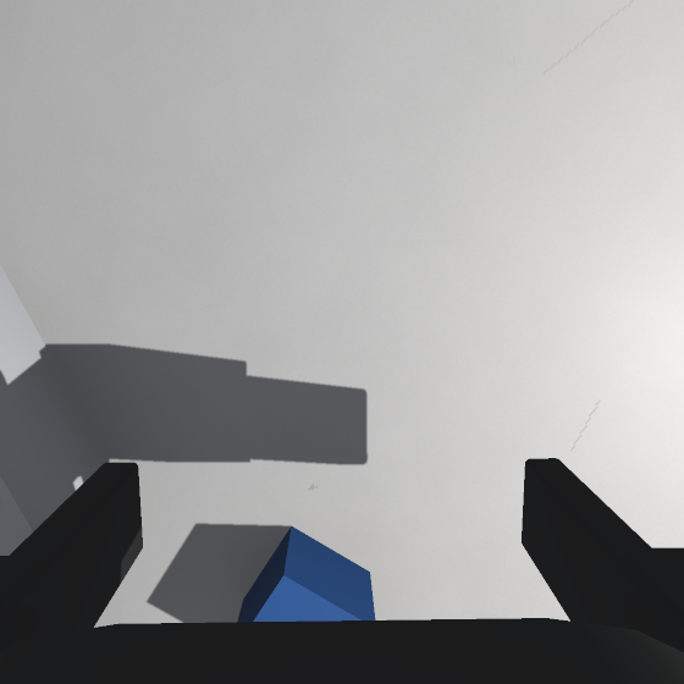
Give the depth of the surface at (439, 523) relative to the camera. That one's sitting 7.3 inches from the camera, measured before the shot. 7.3 inches
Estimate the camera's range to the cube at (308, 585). Approx. 6.3 inches
